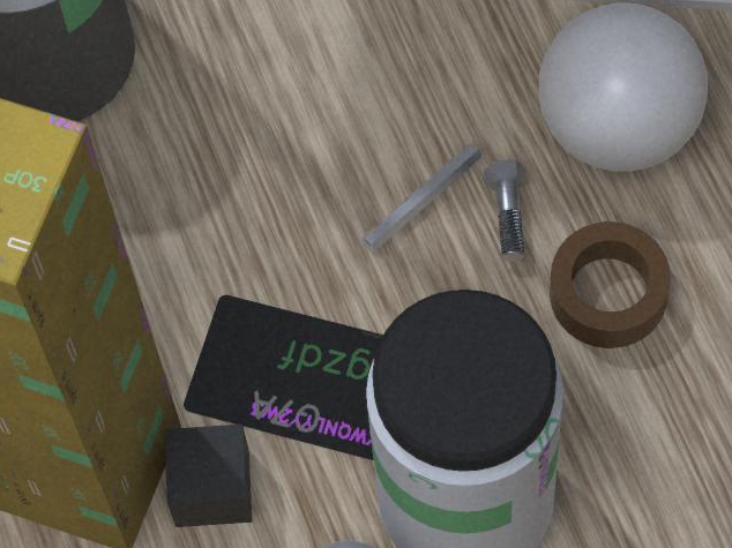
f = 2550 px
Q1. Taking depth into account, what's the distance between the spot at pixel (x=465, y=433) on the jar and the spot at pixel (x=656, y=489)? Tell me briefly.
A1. It's about 6.5 inches.

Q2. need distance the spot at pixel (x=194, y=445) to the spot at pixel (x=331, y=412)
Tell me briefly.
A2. About 2.6 inches, straight-line.

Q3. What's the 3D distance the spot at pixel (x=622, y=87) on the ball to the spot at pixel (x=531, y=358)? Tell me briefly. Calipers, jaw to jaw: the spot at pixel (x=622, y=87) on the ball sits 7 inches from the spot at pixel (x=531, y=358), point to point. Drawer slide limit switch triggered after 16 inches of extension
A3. The stated value is 7 inches.

